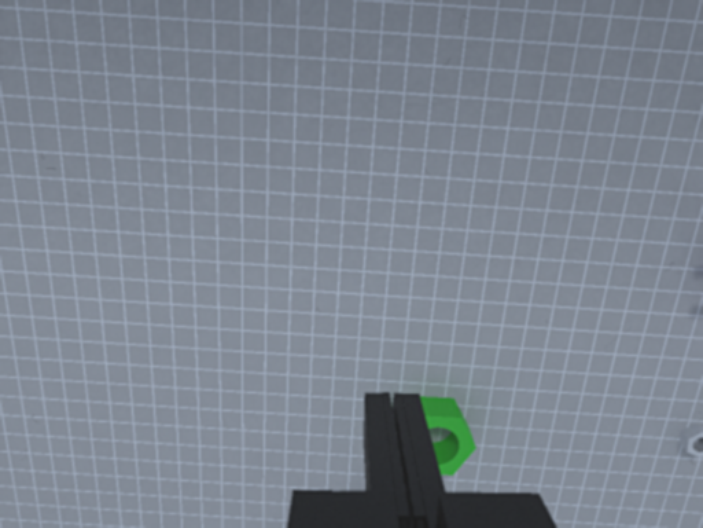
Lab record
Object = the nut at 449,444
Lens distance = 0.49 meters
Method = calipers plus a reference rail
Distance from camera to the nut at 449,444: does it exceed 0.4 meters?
yes

